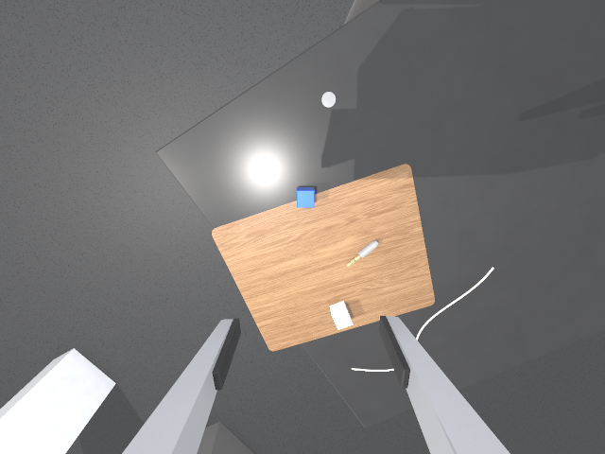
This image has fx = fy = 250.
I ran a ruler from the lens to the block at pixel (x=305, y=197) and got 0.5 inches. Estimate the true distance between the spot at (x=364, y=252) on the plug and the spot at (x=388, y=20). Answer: around 13.2 inches
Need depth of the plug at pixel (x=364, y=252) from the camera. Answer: around 17 inches
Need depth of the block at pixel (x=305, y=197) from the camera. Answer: It looks closer to 15 inches, so I'd double-check that 0.5 inches.
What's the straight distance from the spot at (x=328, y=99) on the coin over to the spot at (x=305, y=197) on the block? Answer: around 5.6 inches
